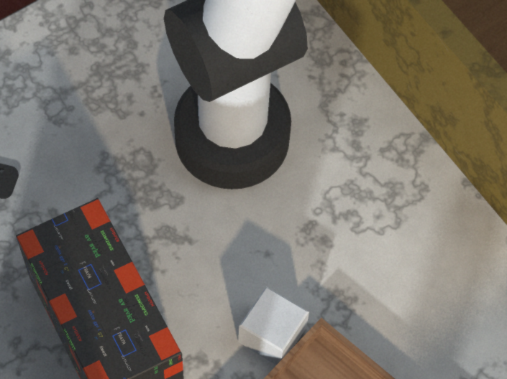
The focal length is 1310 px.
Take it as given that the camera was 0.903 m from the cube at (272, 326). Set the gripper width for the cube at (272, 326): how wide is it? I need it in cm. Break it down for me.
Depth = 90.3 cm (from the question)
Edges: (249, 312), (297, 341)
Size in the image = √((297 − 249)² + (341 − 312)²) = 56 px
Physical size = depth × size in the image ÷ focal length = 90.3 × 56 ÷ 1310 = 3.9 cm
